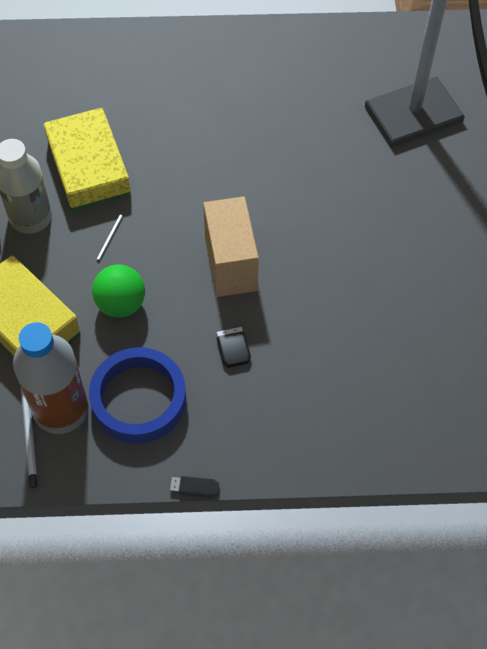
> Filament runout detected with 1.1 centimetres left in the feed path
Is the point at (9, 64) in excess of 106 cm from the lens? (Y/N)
Y.
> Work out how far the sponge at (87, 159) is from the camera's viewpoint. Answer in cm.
Approximately 119.1 cm.
